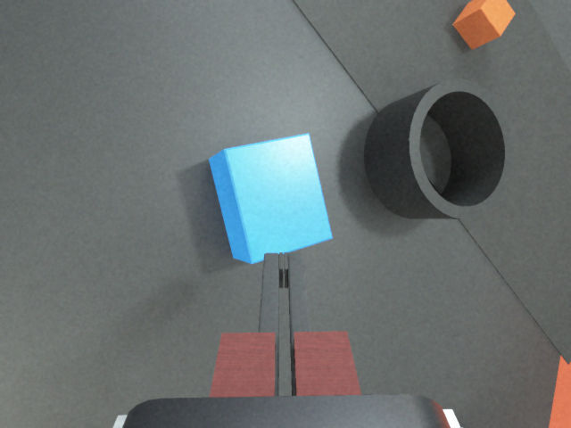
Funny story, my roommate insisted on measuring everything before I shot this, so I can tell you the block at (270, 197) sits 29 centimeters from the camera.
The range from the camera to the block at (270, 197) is 29 centimeters.
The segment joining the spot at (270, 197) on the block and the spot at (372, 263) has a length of 14.9 centimeters.
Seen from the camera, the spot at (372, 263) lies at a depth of 38.7 centimeters.
